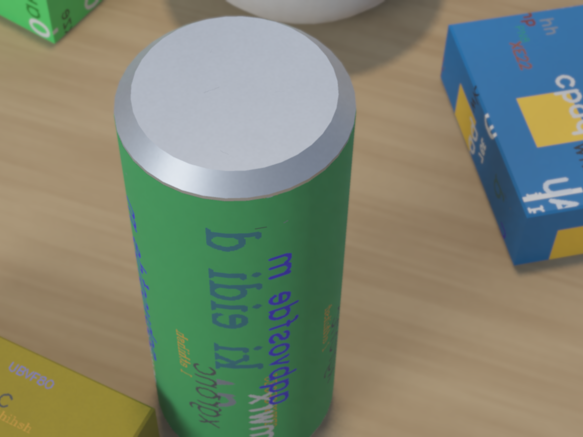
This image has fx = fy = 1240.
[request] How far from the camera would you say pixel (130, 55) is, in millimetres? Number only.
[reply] 459
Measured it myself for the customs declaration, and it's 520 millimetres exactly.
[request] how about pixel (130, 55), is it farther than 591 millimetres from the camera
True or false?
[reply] false
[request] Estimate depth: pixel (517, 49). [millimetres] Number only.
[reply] 481
